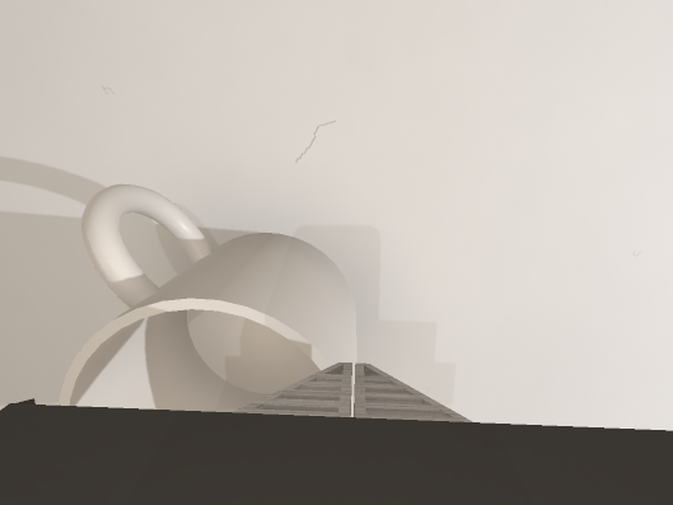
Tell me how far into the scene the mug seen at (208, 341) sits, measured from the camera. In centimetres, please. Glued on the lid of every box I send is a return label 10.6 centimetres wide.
21.8
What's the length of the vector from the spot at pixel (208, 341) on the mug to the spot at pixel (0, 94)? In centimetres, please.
14.1
